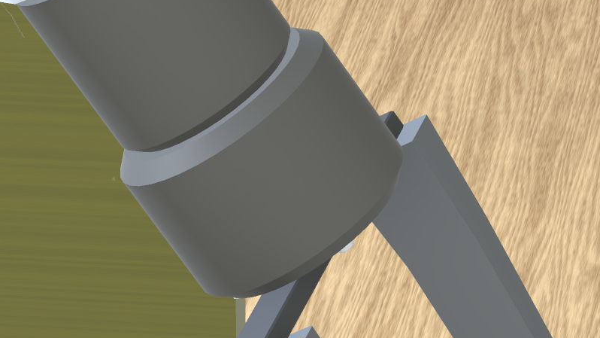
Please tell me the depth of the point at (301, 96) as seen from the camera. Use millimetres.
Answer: 1121
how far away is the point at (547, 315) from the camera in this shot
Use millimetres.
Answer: 3573
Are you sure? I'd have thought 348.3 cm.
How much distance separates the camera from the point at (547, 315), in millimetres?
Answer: 3573
